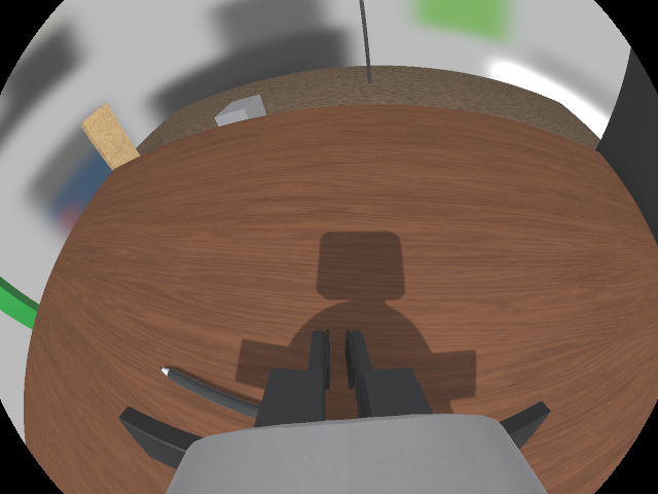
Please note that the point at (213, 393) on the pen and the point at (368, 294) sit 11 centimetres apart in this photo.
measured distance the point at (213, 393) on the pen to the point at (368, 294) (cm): 11
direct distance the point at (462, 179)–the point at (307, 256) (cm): 15
